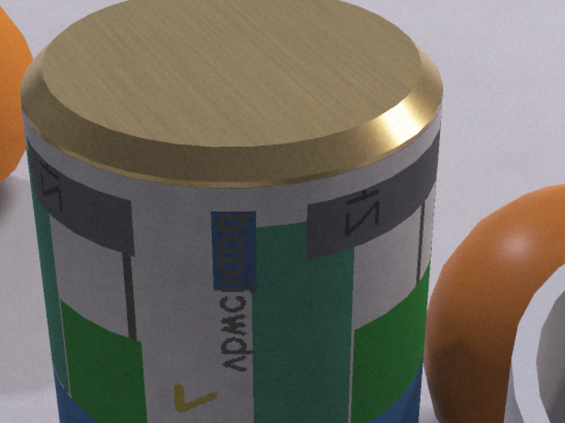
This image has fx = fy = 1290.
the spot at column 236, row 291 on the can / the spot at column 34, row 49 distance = 0.307 metres.
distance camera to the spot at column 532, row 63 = 0.487 metres.
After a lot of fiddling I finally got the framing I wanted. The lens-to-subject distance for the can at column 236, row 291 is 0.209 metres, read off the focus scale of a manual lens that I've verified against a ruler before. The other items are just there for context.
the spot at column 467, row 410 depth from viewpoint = 0.259 metres.
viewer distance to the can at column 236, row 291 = 0.209 metres.
